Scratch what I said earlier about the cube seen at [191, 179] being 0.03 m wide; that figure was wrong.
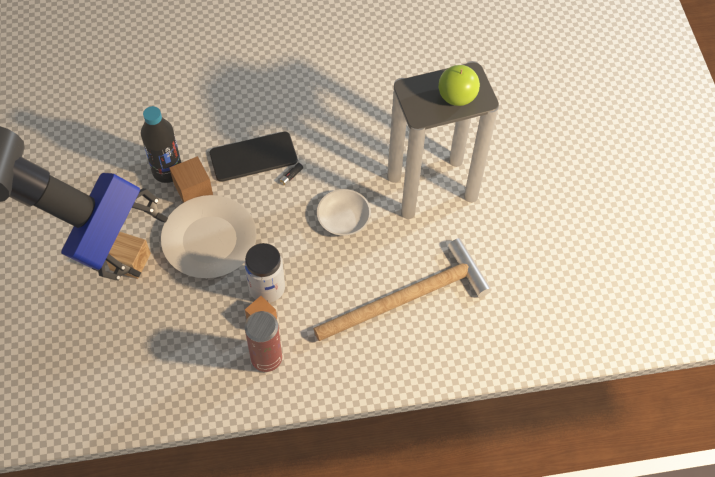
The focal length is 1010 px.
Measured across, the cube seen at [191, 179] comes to 0.06 m.
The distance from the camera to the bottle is 1.76 m.
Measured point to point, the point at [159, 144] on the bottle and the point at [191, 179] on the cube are 0.09 m apart.
